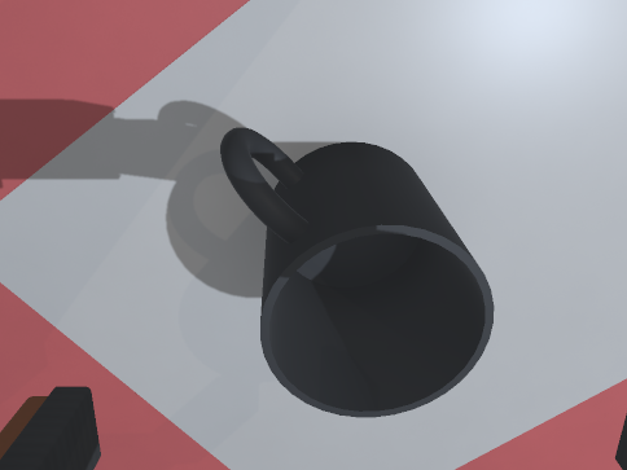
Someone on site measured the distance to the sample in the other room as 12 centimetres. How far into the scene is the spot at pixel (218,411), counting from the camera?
The camera is 30.2 centimetres from the spot at pixel (218,411).

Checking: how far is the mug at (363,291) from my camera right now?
The camera is 25.9 centimetres from the mug at (363,291).

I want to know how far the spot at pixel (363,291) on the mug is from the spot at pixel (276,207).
Estimated: 10.9 centimetres.

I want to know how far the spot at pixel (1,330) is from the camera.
Estimated at 26.9 centimetres.

